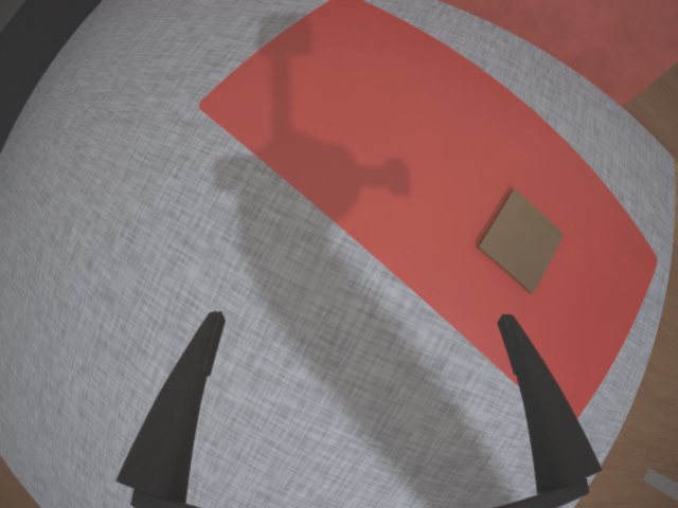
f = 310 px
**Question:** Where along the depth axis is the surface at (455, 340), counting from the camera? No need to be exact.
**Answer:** about 10 inches

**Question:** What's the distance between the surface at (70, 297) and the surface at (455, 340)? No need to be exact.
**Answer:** about 17 inches

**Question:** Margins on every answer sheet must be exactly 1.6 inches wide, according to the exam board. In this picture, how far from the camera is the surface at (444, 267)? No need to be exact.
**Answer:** about 10 inches

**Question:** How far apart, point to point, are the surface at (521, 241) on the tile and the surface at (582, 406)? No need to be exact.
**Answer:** about 8 inches

